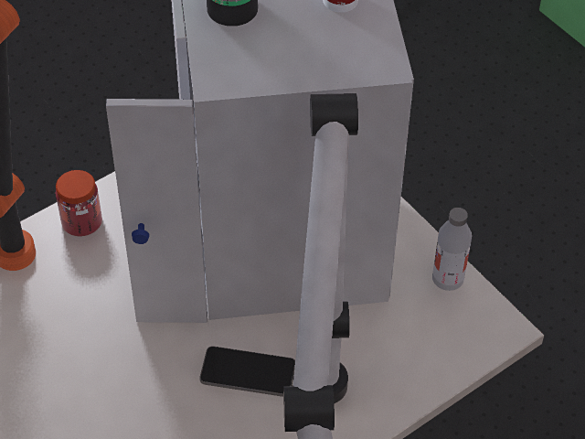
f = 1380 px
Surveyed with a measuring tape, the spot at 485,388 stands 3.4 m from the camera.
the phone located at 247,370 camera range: 2.5 m
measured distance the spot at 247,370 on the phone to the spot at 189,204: 0.37 m
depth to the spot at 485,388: 3.4 m
